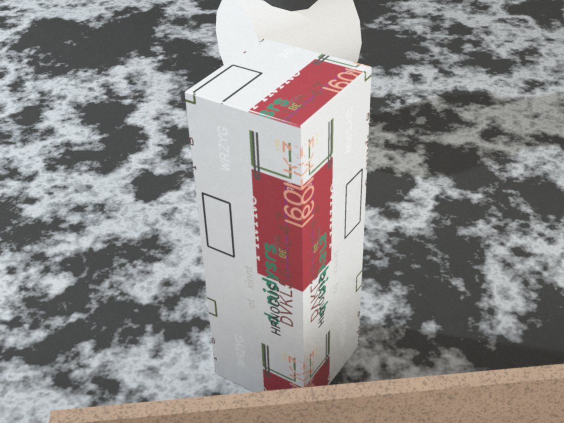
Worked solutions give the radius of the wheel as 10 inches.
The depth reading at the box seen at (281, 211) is 16.1 inches.
